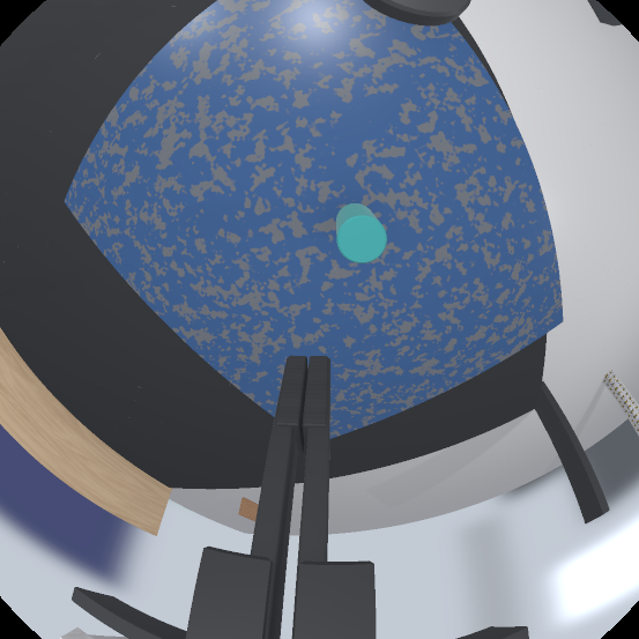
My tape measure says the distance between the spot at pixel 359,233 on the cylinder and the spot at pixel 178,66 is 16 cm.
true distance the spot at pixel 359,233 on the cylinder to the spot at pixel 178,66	16 cm
